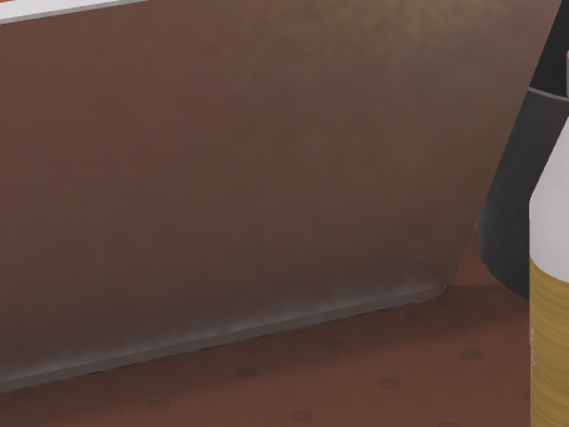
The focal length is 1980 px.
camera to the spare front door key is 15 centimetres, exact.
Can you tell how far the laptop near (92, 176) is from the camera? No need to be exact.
67 centimetres.

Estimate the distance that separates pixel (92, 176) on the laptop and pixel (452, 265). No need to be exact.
19 centimetres.

